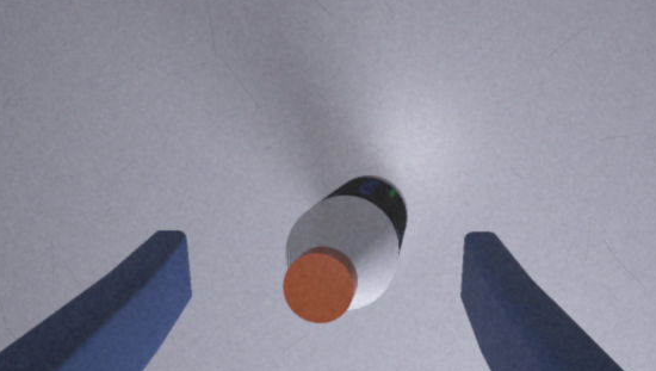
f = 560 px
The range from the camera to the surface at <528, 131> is 15 inches.
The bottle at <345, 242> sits 10 inches from the camera.
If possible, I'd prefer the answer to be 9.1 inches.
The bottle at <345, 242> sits 10 inches from the camera.
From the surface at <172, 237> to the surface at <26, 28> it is 14.5 inches.
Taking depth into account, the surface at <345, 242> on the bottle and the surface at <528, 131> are 7.7 inches apart.
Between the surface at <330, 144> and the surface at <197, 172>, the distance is 4.2 inches.
